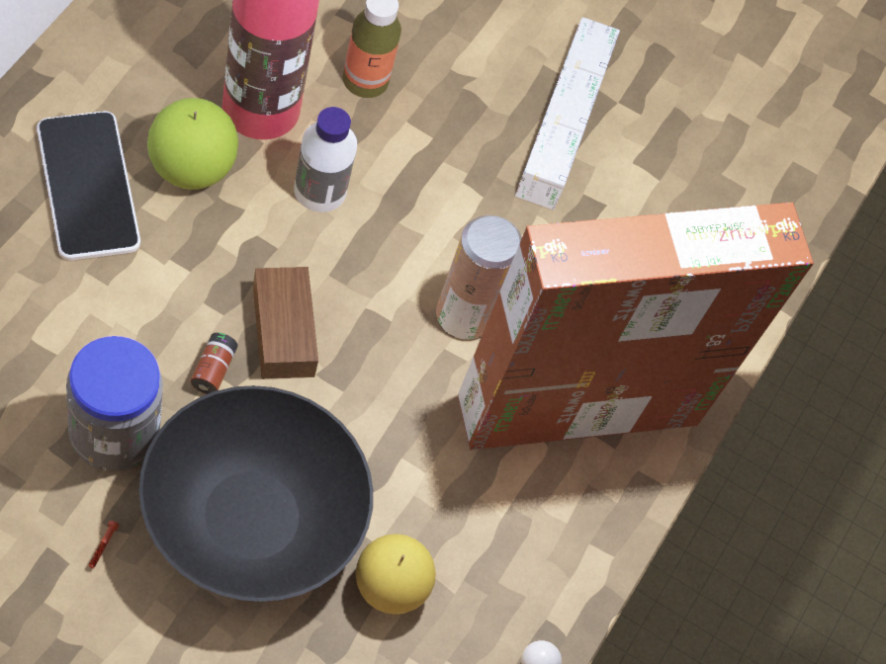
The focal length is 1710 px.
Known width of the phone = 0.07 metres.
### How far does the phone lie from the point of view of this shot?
About 1.51 metres

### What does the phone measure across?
0.07 metres

